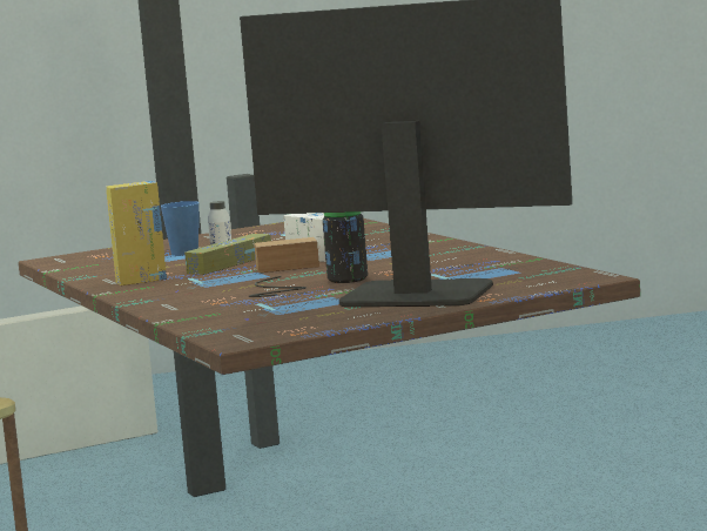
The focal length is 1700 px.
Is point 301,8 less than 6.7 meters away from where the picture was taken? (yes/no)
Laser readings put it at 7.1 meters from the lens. No.
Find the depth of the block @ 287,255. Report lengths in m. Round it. 3.7 meters.
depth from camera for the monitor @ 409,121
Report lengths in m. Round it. 3.2 meters.
